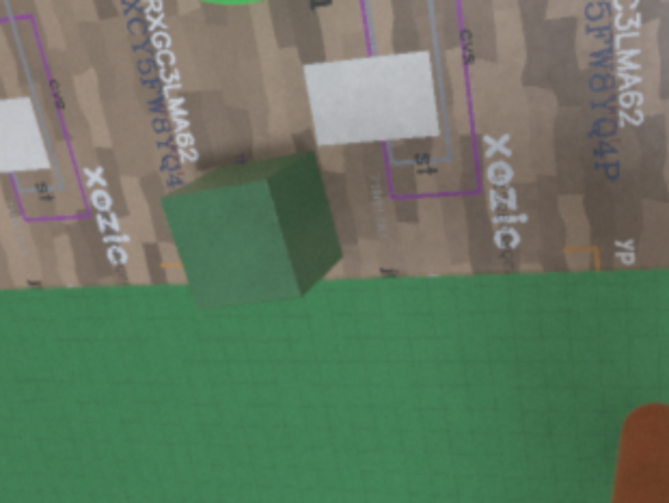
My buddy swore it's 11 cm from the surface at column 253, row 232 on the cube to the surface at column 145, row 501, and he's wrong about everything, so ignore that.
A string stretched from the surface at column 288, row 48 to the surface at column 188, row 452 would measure 106 cm.
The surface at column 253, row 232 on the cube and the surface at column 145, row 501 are 116 cm apart.
